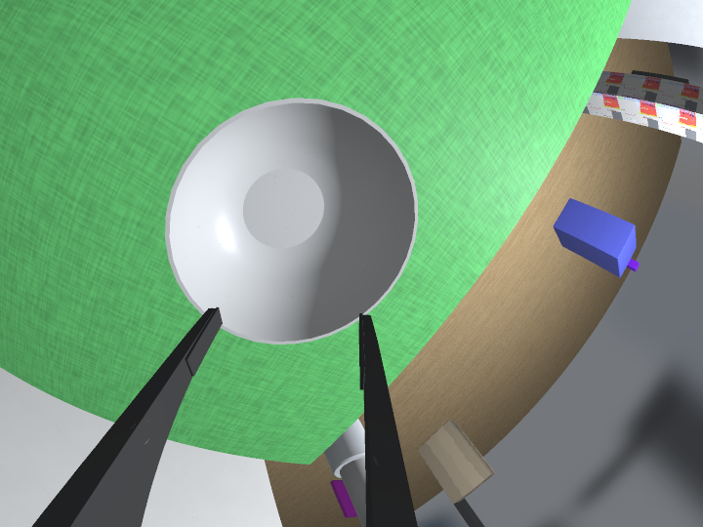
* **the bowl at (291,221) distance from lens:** 26.5cm.
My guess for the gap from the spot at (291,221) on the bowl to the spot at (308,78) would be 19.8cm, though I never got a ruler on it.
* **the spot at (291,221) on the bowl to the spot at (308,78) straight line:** 12.4cm.
